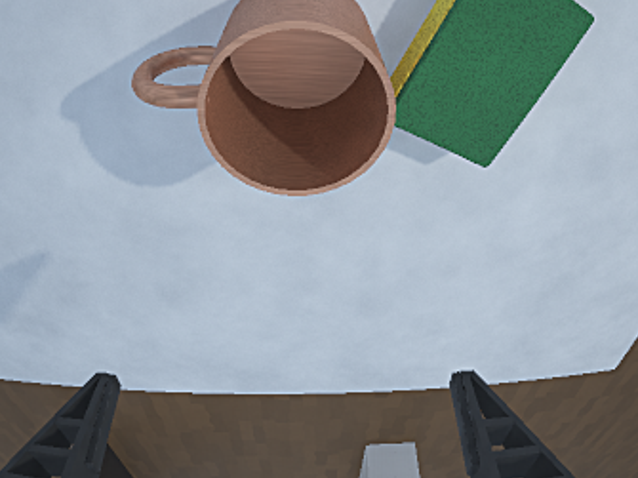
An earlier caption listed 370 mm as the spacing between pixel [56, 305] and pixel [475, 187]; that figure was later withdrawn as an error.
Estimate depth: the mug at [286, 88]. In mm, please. approximately 269 mm
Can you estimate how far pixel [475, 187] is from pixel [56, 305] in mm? approximately 345 mm
